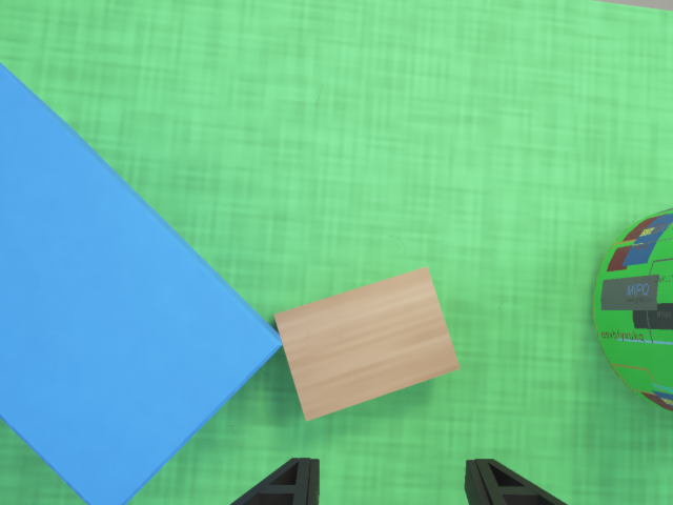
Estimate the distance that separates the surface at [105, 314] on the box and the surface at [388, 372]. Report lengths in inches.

My estimate is 3.3in.

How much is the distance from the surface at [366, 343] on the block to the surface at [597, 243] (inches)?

They're about 3.9in apart.

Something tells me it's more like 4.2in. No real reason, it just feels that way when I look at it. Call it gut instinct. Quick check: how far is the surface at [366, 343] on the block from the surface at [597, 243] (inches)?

3.9in

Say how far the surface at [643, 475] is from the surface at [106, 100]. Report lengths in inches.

About 9in apart.

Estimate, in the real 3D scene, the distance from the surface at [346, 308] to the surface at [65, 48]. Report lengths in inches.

Roughly 5.2in in a straight line.

